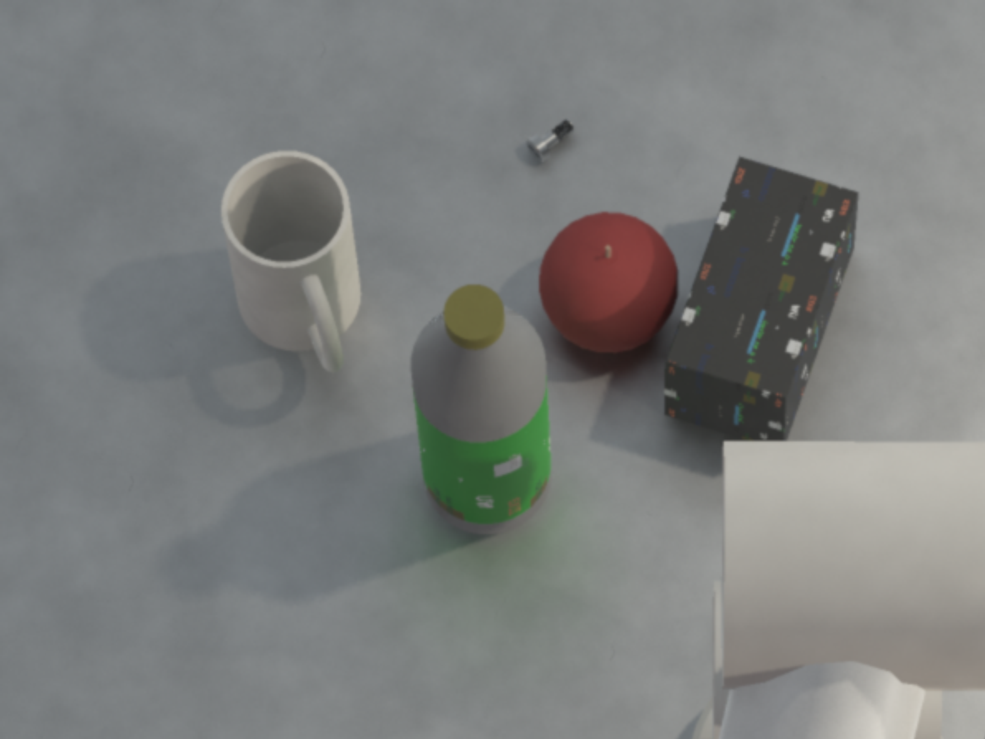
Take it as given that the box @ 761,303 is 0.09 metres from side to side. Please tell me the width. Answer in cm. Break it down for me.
Physical size = 9.0 cm (as stated)
No estimate is needed, so the answer is 9.0 cm.
